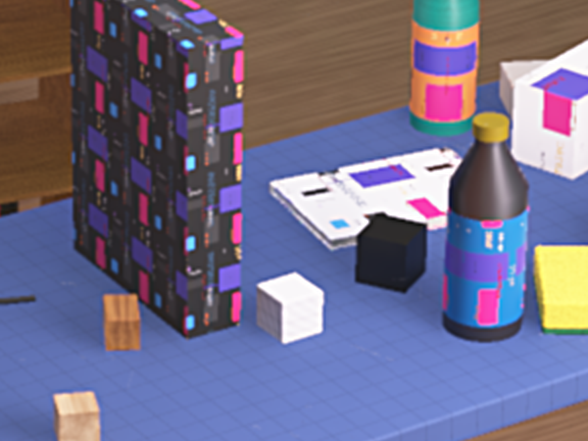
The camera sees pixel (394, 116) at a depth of 11.4ft.
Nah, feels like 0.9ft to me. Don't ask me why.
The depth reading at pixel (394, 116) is 11.4ft.
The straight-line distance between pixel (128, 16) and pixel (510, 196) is 1.2ft.
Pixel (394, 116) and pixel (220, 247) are 1.5ft apart.
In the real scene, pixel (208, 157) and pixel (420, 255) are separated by 0.8ft, point to point.
